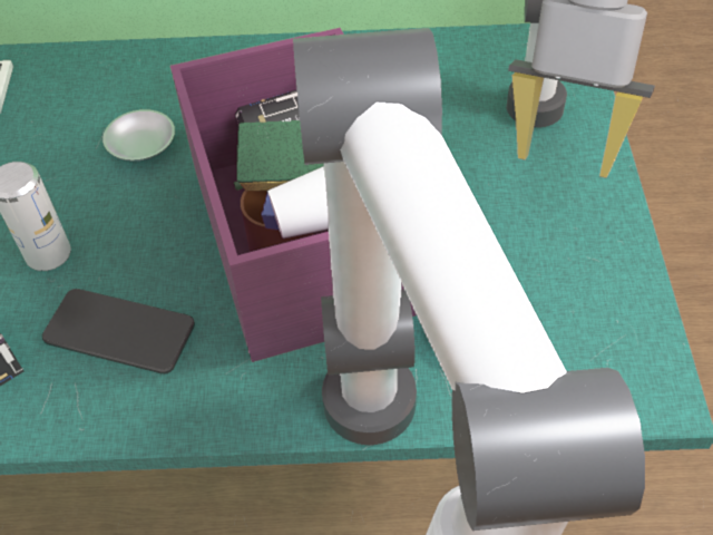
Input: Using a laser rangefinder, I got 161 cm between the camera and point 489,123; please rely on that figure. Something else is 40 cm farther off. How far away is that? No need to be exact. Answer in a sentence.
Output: Going by the figure you gave, it's 201 cm.
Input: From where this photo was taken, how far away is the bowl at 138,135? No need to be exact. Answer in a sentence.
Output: The depth is 161 cm.
